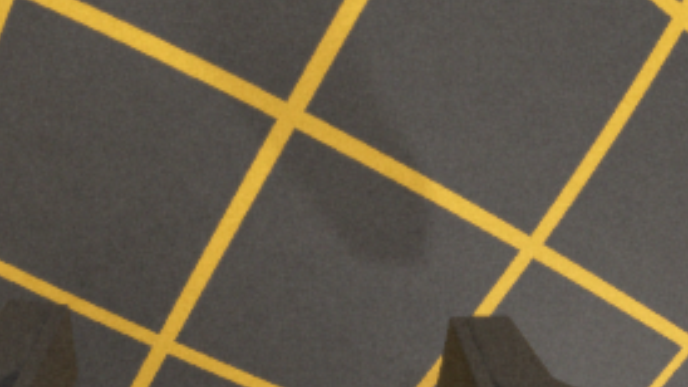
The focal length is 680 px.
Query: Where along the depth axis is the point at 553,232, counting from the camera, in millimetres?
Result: 118mm
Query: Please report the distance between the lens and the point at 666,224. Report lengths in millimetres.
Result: 120mm
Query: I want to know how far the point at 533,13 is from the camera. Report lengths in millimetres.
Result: 103mm
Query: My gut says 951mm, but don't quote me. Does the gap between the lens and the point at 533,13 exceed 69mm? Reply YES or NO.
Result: YES
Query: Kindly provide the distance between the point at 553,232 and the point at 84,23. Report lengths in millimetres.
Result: 86mm
